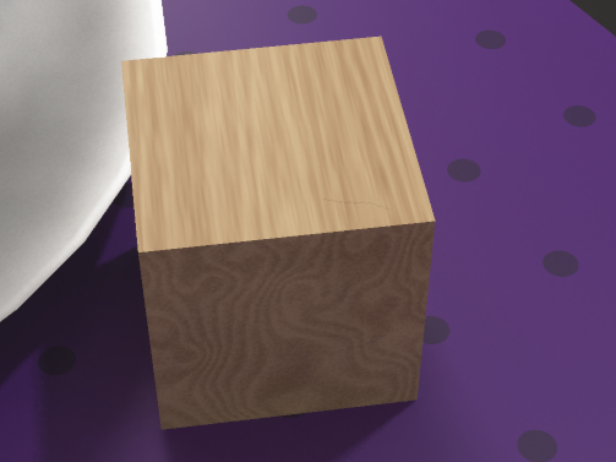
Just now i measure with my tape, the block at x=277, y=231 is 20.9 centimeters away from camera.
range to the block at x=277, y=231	20.9 centimeters
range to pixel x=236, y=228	20.9 centimeters
